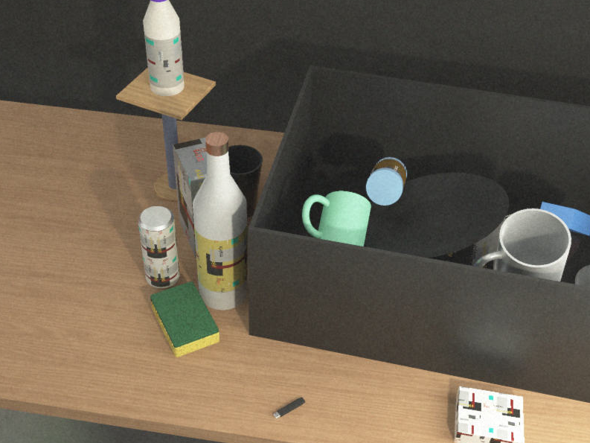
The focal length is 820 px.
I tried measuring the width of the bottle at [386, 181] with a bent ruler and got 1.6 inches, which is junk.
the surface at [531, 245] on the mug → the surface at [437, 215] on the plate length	5.9 inches
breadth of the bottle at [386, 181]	2 inches
